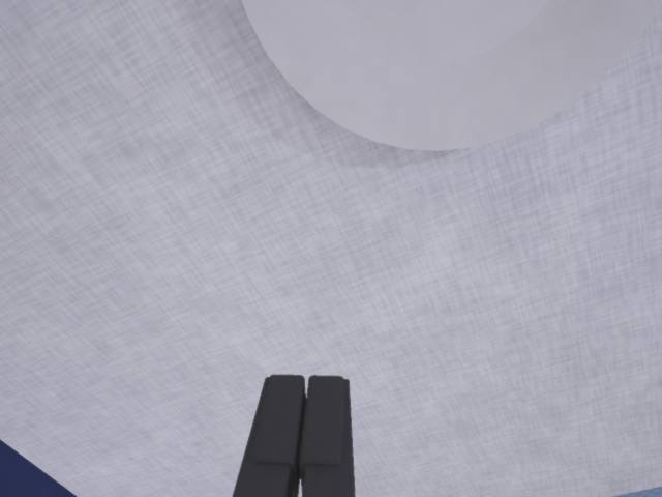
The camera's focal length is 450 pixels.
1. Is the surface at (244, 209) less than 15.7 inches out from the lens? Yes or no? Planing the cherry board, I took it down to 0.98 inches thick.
yes
